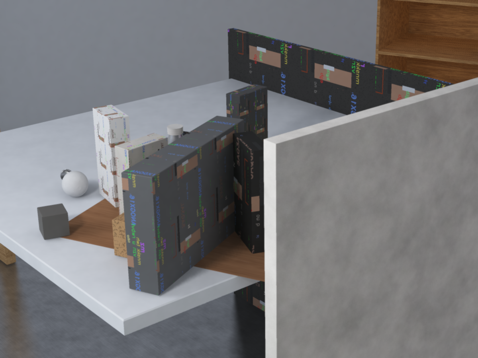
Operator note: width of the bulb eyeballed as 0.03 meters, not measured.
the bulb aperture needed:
0.05 meters
